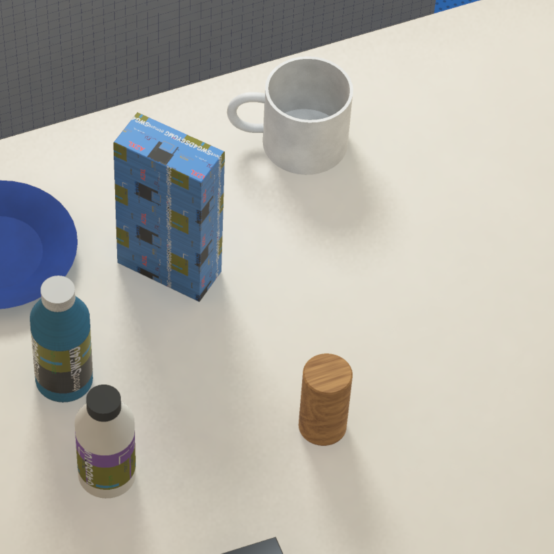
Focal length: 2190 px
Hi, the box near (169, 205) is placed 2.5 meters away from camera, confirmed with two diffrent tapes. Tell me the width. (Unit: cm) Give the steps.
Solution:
Distance = 250.0 cm (given)
Endpoints: (116, 205), (223, 208)
Apparent span = sqrt((223 - 116)^2 + (208 - 205)^2) = 107 px
Physical span = distance * apparent span / focal length = 250.0 * 107 / 2190 = 12.2 cm
